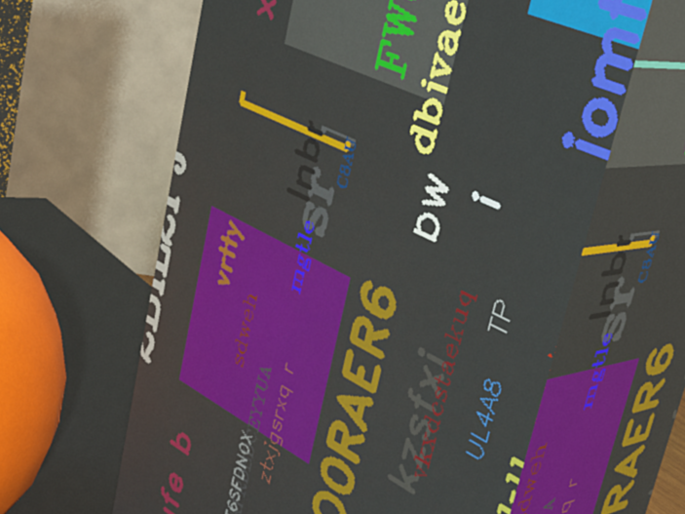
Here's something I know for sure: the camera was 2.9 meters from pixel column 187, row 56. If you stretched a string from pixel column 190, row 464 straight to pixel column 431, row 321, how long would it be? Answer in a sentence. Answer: It comes to 0.072 meters.
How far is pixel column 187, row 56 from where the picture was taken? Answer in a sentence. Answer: The camera is 2.9 meters from pixel column 187, row 56.
